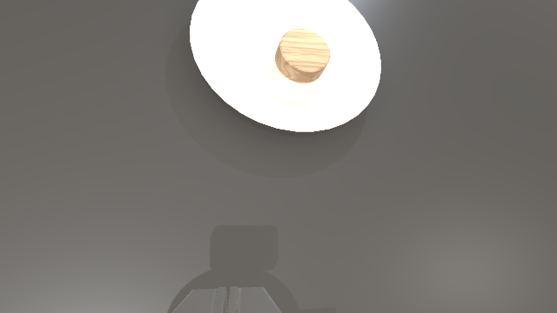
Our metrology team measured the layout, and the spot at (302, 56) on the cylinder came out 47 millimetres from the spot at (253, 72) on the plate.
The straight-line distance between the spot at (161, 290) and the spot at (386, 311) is 175 millimetres.
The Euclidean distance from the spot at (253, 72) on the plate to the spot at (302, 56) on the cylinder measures 47 millimetres.
